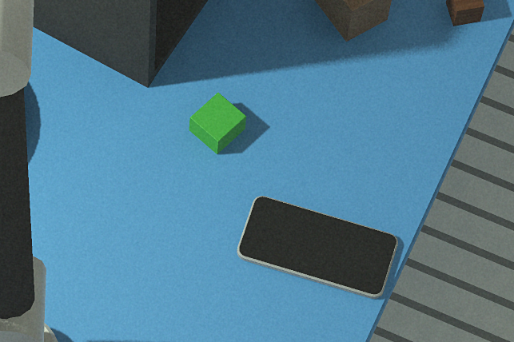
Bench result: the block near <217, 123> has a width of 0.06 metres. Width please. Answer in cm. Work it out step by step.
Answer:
True size = 6.0 cm (from the question)
Answer: 6.0 cm
